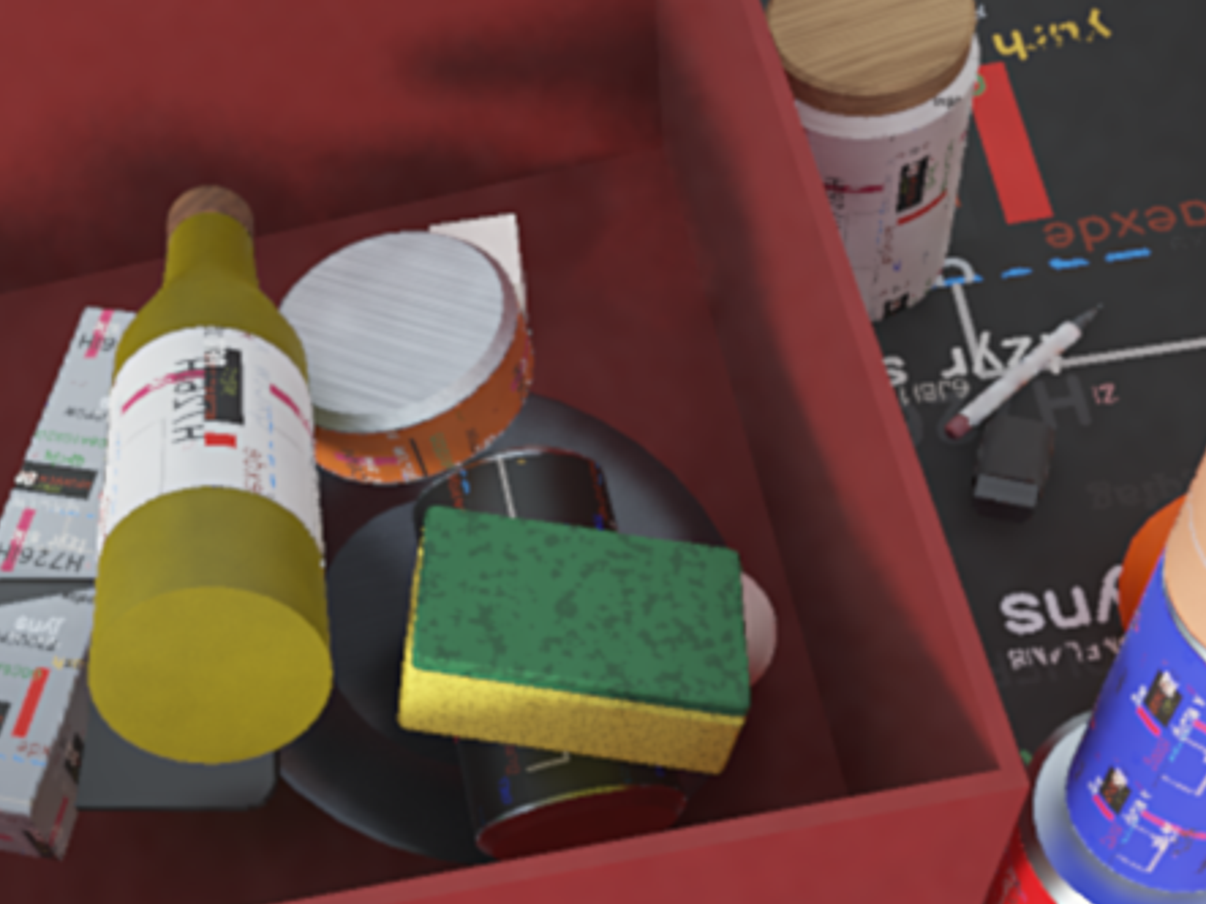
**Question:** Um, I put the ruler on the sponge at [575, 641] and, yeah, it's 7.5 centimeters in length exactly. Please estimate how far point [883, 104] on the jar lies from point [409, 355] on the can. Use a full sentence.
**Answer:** As the crow flies, point [883, 104] on the jar to point [409, 355] on the can is 16.3 centimeters.

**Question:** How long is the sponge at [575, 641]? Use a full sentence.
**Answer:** The overall length of the sponge at [575, 641] works out to 7.5 centimeters.

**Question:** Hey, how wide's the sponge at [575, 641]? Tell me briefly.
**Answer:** The true width of the sponge at [575, 641] is 5.2 centimeters.

